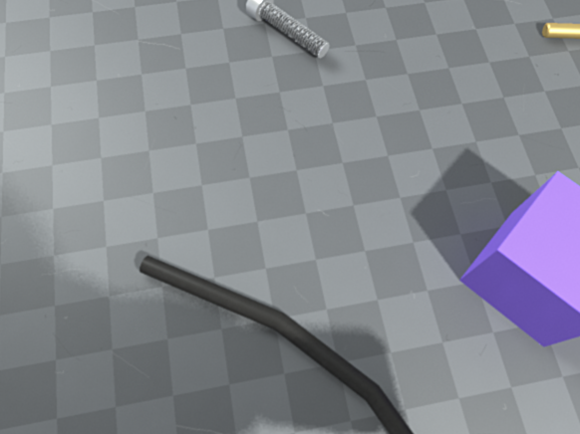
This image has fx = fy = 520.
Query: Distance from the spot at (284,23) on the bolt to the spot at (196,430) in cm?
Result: about 17.1 cm
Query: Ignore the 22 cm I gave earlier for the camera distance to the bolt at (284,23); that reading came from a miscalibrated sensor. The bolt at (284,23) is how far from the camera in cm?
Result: about 23.3 cm
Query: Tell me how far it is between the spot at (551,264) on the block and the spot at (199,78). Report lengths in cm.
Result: about 16 cm
